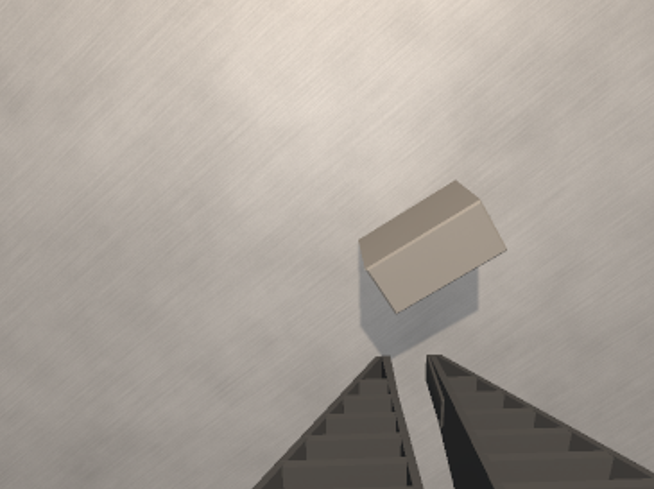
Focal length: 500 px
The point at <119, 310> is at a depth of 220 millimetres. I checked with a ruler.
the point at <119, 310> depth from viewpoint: 220 millimetres.
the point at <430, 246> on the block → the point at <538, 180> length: 64 millimetres.
